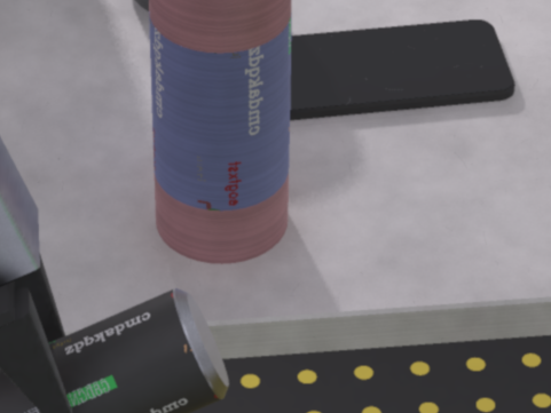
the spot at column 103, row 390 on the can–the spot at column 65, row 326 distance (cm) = 28.5
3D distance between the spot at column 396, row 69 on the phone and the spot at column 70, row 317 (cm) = 28.3
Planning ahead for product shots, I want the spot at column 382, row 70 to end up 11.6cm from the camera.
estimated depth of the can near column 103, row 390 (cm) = 105.2
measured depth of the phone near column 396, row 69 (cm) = 149.4
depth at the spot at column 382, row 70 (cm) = 149.3
